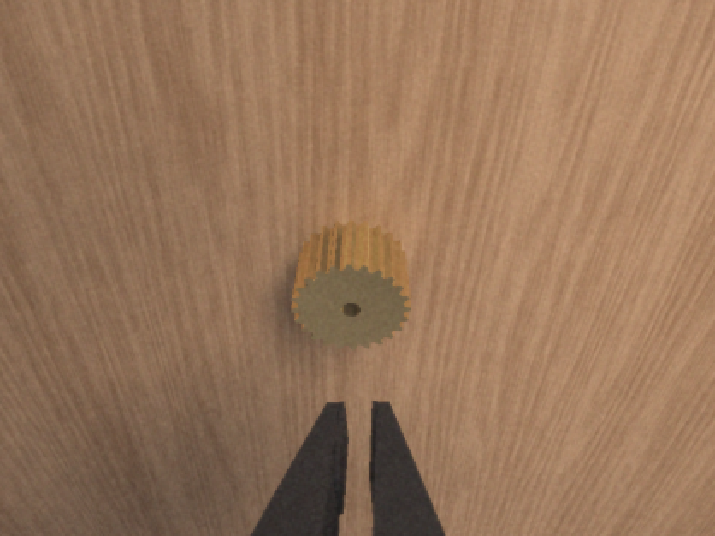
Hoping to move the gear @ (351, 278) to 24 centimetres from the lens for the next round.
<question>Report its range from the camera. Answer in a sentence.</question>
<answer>The camera sees the gear @ (351, 278) at a depth of 15.9 centimetres.</answer>
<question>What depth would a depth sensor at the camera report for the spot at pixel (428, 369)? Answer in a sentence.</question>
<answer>The spot at pixel (428, 369) is at a depth of 21.4 centimetres.</answer>
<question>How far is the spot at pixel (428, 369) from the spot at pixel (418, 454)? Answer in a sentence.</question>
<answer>Taking depth into account, the spot at pixel (428, 369) and the spot at pixel (418, 454) are 5.6 centimetres apart.</answer>
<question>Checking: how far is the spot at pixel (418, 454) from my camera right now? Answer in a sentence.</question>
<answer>Measured from the camera, the spot at pixel (418, 454) is 25.1 centimetres away.</answer>
